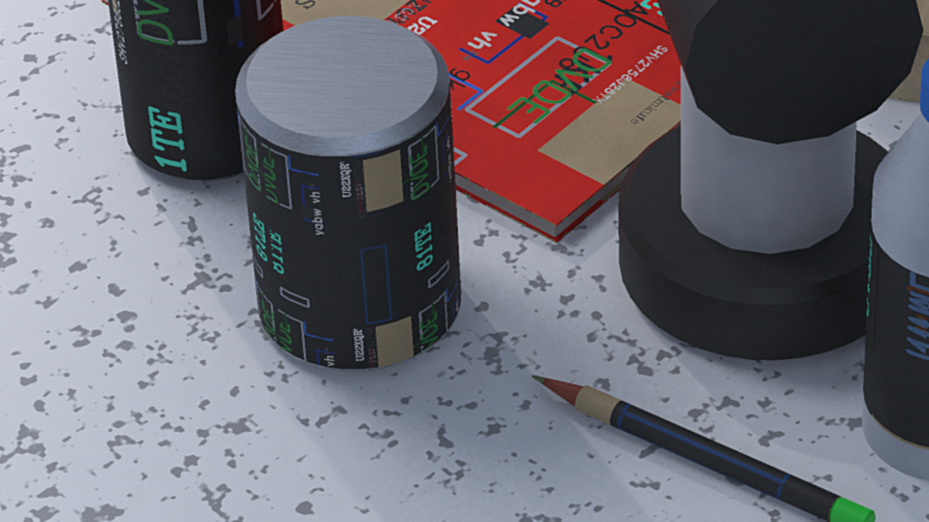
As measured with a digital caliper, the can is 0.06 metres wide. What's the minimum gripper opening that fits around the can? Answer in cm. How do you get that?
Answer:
Real size ≈ 6.0 cm (from the question)
Answer: 6.0 cm
